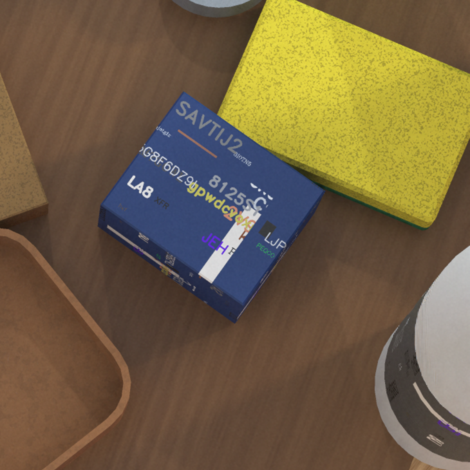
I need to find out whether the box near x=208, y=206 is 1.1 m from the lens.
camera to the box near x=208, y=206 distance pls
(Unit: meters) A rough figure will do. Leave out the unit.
1.4
